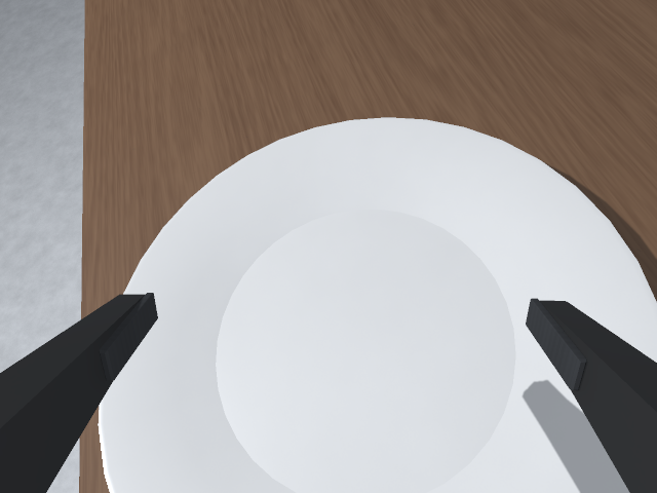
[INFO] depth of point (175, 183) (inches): 12
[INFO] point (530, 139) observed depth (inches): 11
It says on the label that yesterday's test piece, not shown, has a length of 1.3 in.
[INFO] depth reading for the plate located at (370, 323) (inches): 9
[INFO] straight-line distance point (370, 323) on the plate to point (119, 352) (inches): 6
